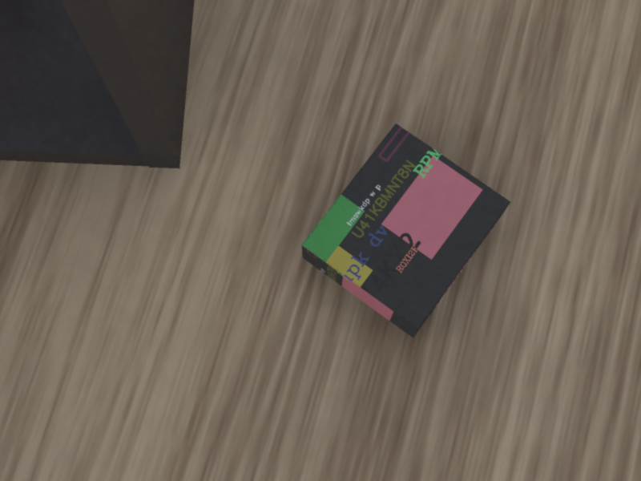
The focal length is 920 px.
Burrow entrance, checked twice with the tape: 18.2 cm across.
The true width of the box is 7.1 cm.
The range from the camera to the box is 46.1 cm.
